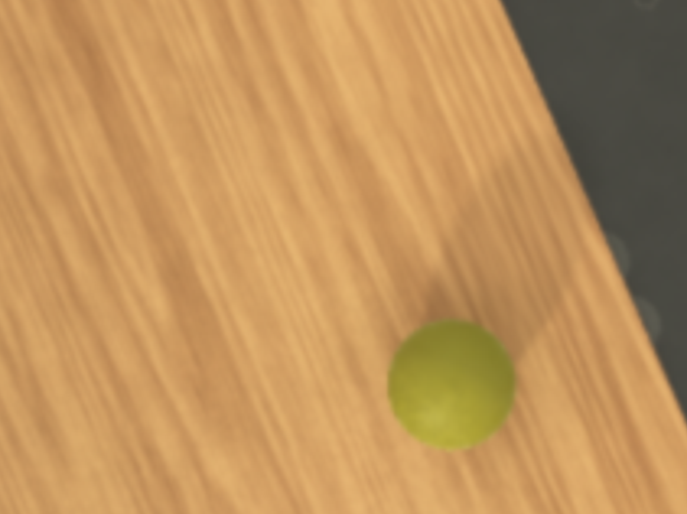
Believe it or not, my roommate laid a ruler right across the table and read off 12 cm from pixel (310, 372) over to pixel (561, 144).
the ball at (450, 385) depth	45.7 cm
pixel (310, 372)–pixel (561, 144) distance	12 cm
